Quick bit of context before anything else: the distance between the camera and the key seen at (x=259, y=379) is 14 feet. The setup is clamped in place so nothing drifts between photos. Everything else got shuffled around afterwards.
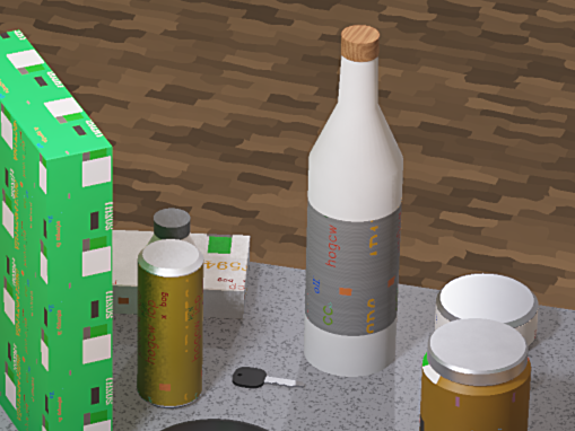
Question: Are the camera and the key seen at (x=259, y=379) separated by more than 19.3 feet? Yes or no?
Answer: no

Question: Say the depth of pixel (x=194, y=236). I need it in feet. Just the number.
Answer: 14.5

